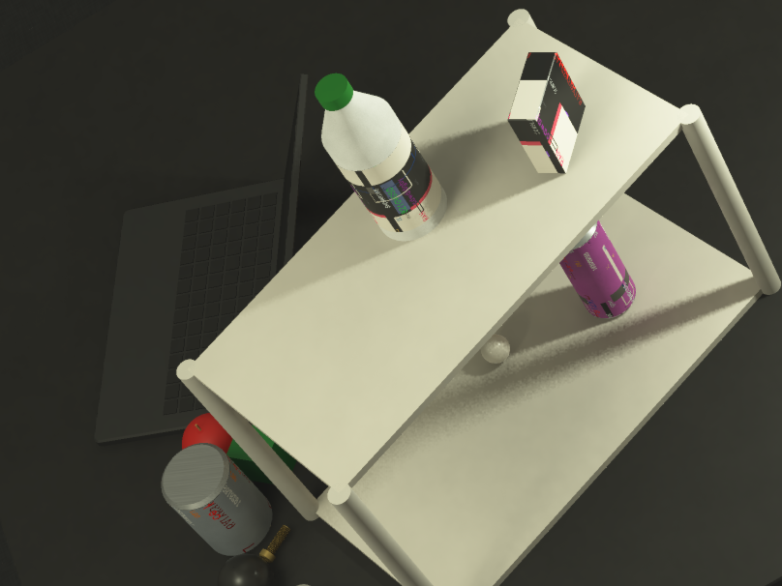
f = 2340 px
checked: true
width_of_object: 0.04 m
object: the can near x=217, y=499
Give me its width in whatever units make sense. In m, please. 0.04 m
